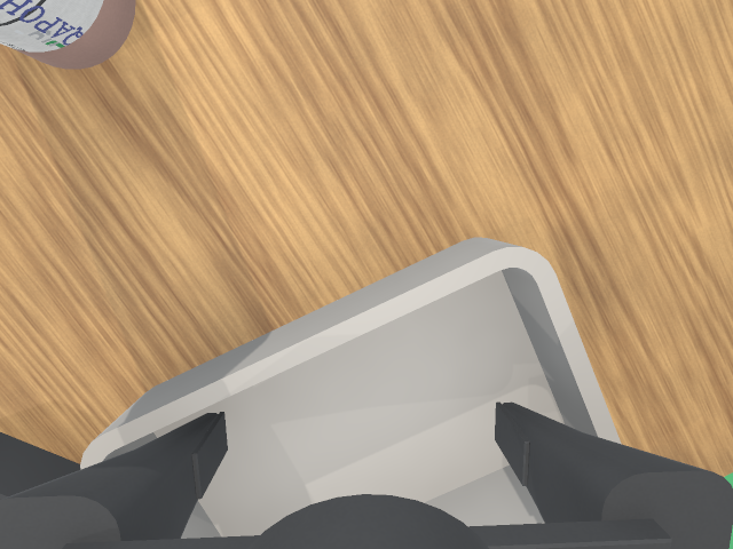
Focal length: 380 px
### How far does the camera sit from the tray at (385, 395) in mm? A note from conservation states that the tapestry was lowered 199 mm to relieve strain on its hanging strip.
148

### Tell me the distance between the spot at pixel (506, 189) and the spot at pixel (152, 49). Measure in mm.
129

